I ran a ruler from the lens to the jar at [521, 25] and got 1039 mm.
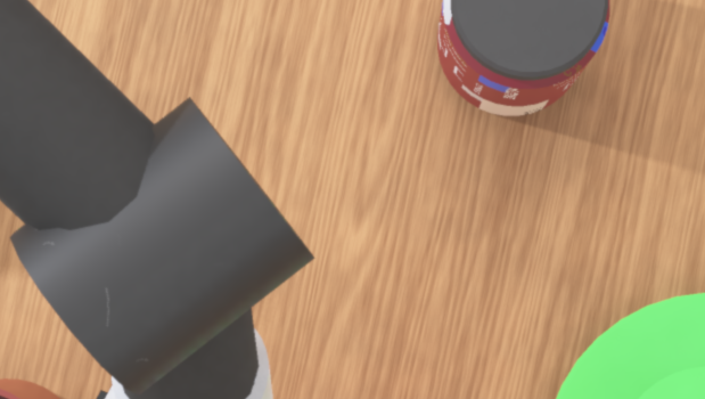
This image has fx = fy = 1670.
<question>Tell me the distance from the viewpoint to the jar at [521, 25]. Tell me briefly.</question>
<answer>The answer is 1039 mm.</answer>
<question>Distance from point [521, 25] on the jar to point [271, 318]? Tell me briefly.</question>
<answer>299 mm</answer>
